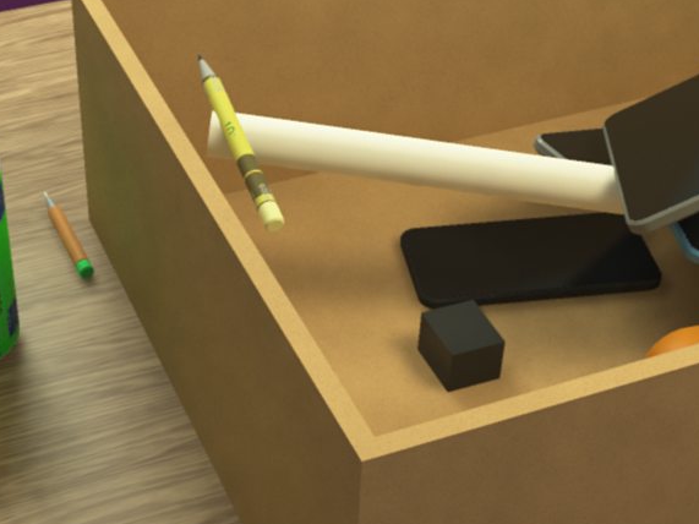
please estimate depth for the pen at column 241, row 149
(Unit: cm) 81.2
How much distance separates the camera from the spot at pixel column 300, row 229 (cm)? 97.8
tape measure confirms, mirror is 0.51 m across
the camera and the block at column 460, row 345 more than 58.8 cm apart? Yep.
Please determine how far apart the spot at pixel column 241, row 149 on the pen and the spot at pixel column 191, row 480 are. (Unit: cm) 17.3
